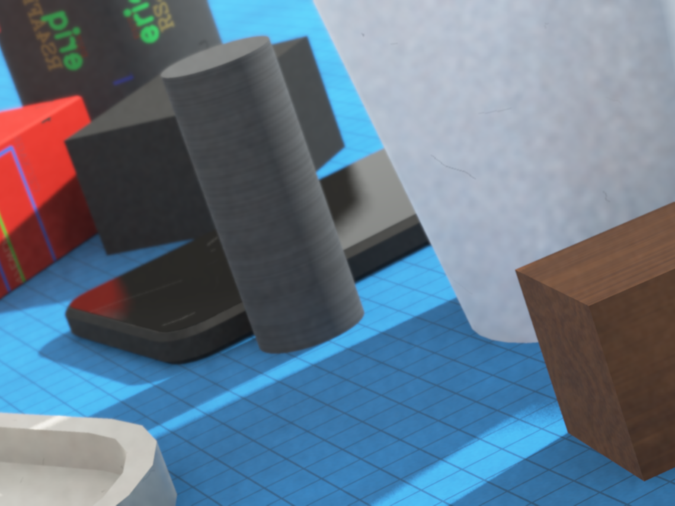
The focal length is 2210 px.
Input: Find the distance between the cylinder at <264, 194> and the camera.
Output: roughly 47.4 cm
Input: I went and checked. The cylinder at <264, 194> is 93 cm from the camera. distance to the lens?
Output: 93 cm
